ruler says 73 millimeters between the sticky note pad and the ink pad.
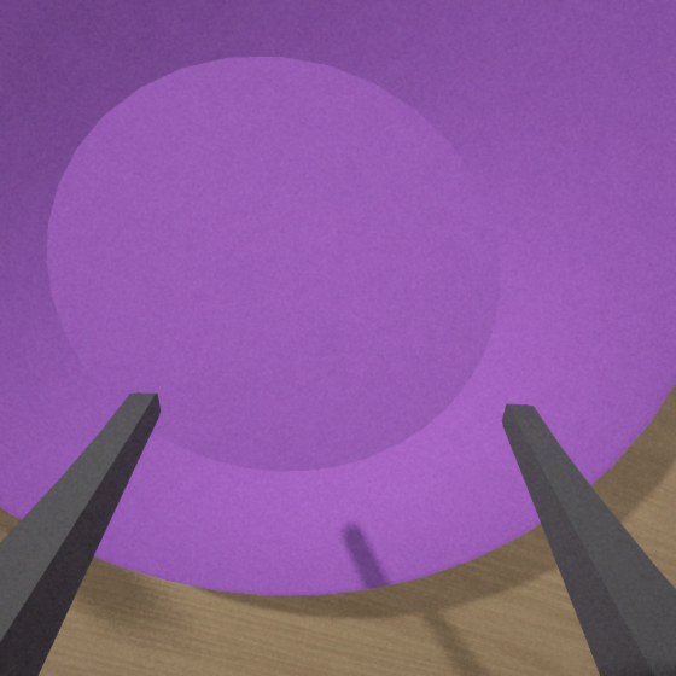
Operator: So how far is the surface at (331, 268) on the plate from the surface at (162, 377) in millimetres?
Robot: approx 69 millimeters
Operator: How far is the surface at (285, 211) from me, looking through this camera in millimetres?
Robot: It's roughly 132 millimeters from the lens.
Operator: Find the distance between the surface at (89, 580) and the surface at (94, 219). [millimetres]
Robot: The distance is about 177 millimeters.
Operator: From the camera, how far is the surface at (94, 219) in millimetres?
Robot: Approximately 132 millimeters.
